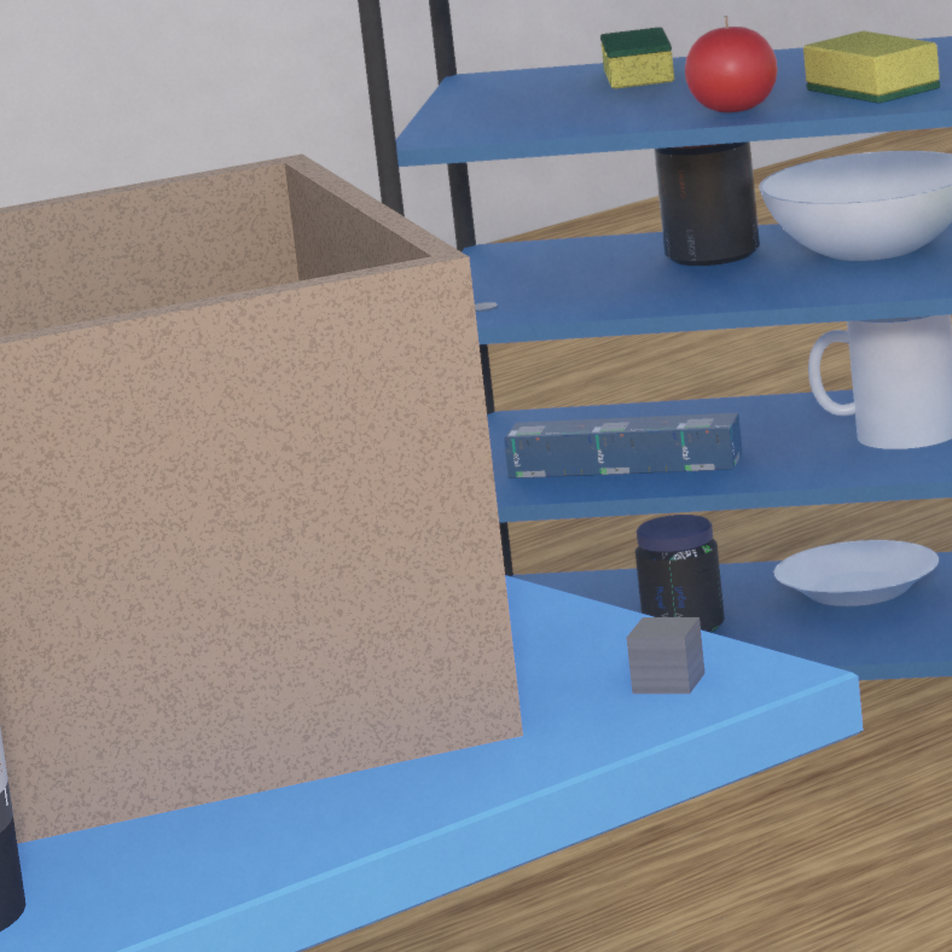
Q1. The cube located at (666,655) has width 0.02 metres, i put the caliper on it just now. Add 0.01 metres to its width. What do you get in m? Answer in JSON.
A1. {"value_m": 0.03}

